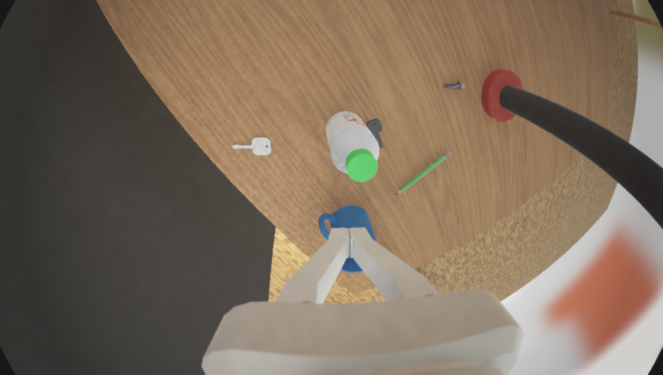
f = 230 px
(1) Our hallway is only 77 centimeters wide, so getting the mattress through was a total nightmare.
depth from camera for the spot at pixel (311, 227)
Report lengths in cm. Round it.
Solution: 40 centimeters.
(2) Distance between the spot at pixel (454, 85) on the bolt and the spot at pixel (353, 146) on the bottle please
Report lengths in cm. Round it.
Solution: 19 centimeters.
